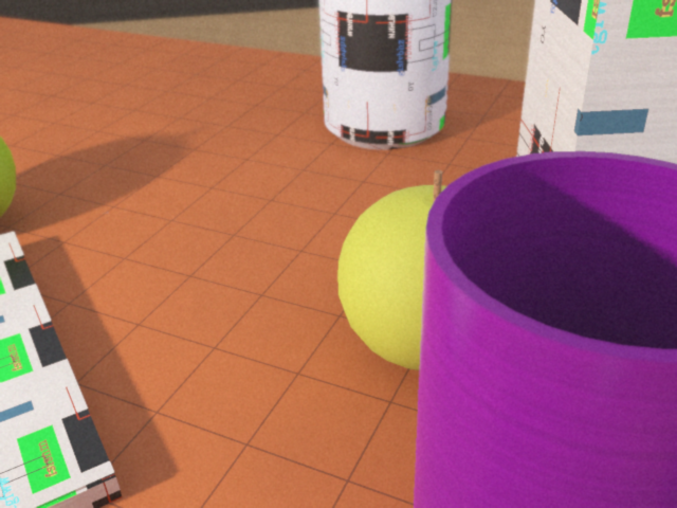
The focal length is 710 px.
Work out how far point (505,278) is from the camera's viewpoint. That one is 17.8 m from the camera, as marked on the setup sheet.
17.8 m can't be right. It looks like about 17.8 cm.

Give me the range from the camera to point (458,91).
46.3 cm

